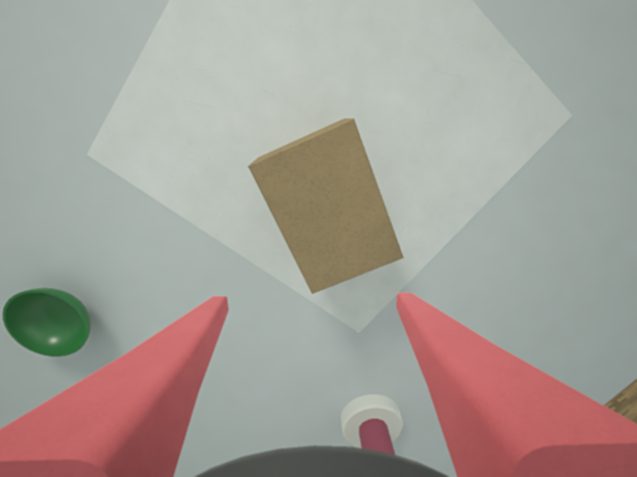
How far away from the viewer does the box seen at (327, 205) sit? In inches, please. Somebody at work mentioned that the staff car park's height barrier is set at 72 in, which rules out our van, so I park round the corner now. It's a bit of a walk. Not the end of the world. That's 11 in.
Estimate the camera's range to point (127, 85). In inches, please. Approximately 12 in.
